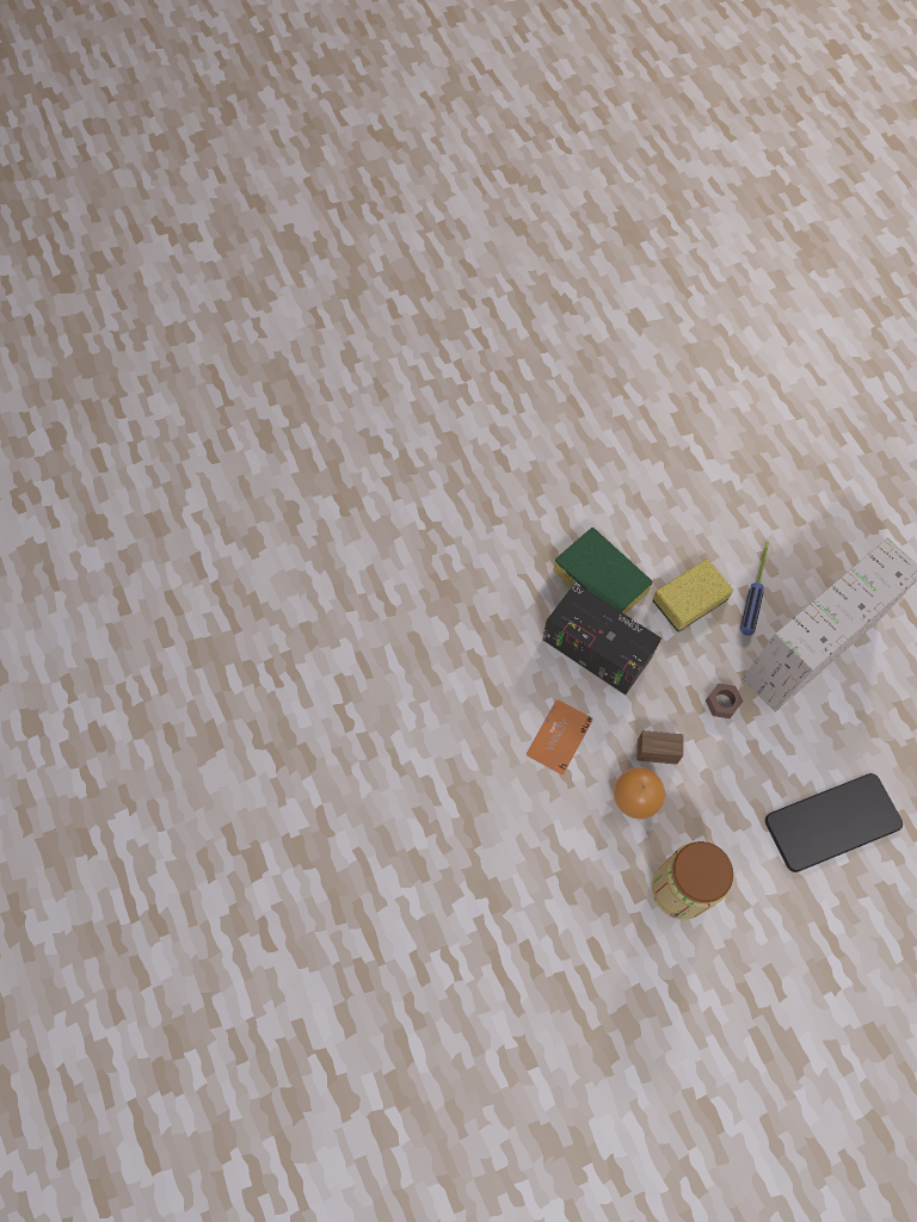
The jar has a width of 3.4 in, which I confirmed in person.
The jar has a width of 3.4 in.
